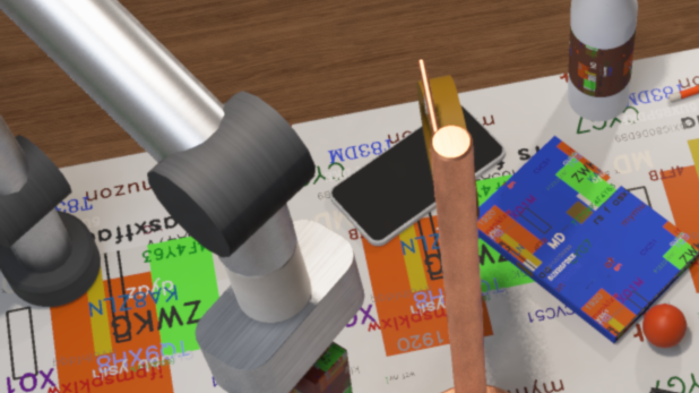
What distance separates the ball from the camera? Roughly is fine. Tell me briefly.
About 1.4 meters.
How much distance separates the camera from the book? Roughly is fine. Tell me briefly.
About 1.5 meters from the camera.
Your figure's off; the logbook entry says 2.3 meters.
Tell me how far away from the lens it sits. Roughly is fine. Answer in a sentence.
The camera is 2.3 meters from the book.
